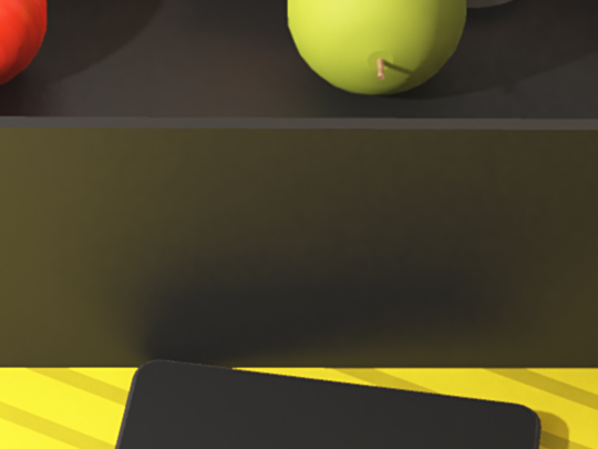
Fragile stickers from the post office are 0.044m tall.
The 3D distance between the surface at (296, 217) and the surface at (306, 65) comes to 0.184m.
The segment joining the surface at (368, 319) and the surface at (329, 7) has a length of 0.144m.
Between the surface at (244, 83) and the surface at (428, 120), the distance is 0.201m.
